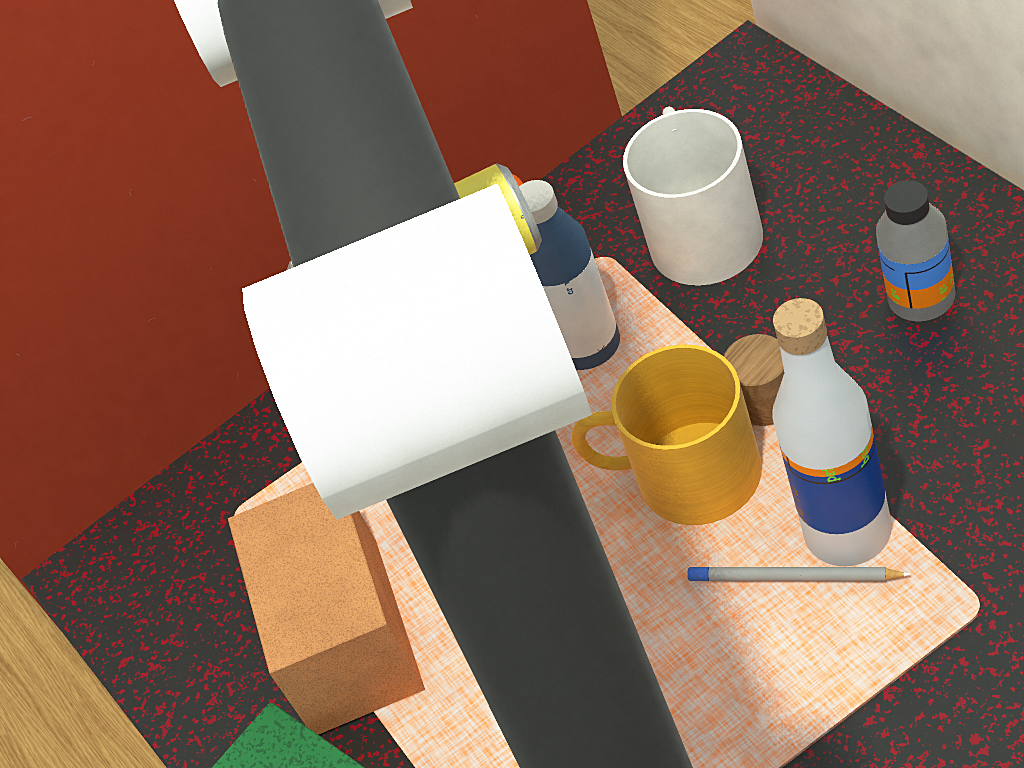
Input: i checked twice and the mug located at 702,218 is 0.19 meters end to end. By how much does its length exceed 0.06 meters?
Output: 0.13 meters
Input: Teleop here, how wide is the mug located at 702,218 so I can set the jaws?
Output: roughly 0.12 meters
